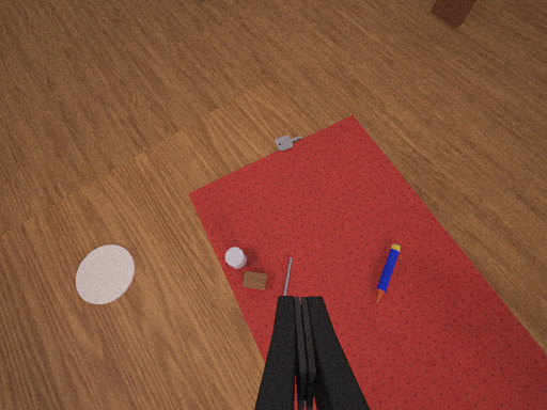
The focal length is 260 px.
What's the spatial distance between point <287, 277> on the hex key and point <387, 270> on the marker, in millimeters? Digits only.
146
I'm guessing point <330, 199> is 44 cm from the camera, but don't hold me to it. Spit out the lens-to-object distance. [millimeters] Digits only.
437
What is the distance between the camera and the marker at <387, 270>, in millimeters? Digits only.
382
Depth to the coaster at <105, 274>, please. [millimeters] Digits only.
402
